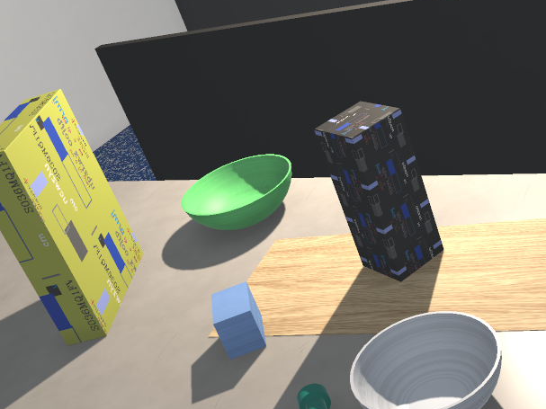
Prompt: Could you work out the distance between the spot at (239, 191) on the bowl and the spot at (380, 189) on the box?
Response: 42 cm

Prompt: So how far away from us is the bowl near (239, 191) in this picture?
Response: 130 cm

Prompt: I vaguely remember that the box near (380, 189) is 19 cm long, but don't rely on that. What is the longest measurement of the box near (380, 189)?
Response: 20 cm

